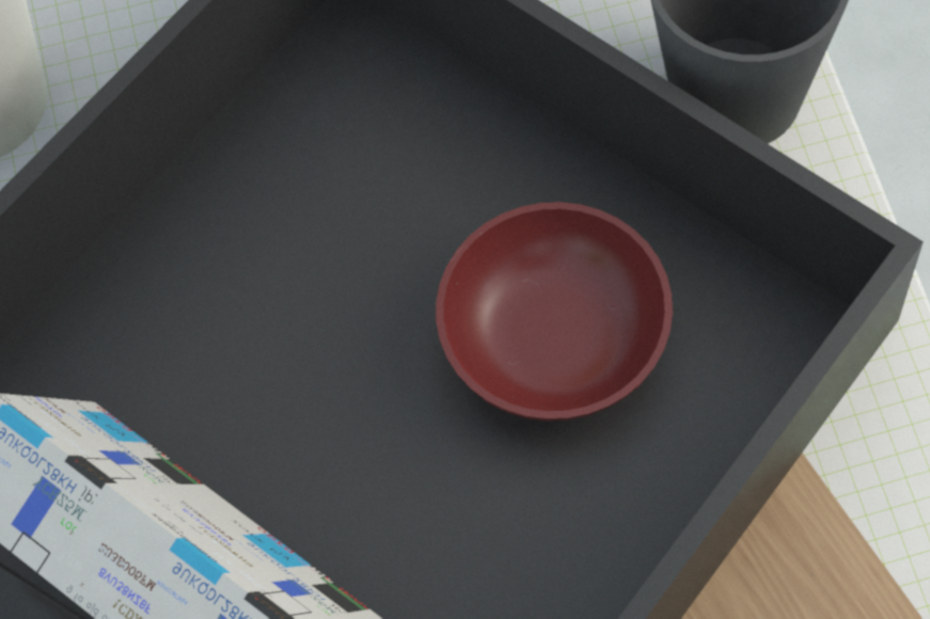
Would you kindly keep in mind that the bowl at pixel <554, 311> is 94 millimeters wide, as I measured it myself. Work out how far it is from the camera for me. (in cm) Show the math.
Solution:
Real size = 9.4 cm, as given
Opposite edges: (437, 311), (672, 311)
Size in the image = 672 − 437 = 235 px
Focal length ≈ 2010 px
Depth = focal length × real size / size in the image = 2010 × 9.4 / 235 = 80.4 cm
